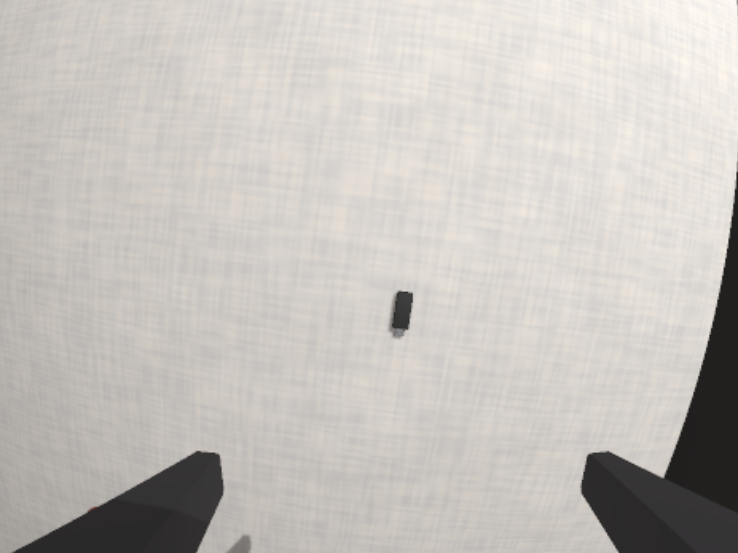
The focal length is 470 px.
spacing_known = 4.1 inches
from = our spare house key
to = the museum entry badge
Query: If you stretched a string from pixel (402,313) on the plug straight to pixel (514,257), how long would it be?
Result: roughly 4.3 inches
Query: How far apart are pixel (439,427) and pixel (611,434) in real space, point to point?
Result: roughly 7.3 inches
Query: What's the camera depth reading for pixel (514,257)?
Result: roughly 15.6 inches
